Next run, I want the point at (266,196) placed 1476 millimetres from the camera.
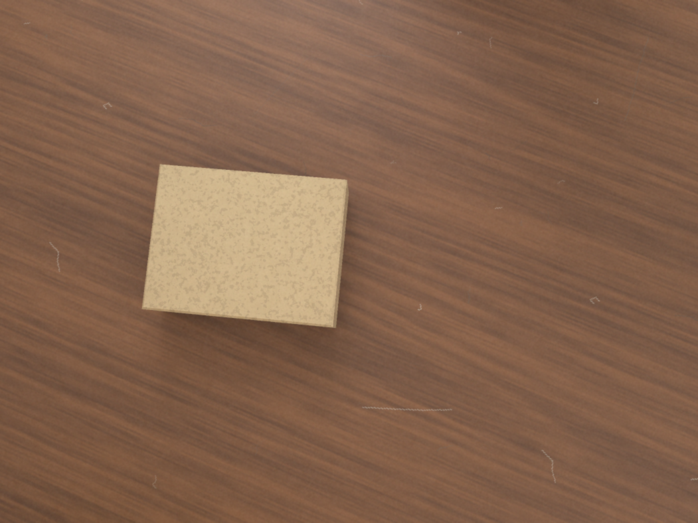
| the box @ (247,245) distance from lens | 271 millimetres. |
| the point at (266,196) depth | 273 millimetres. |
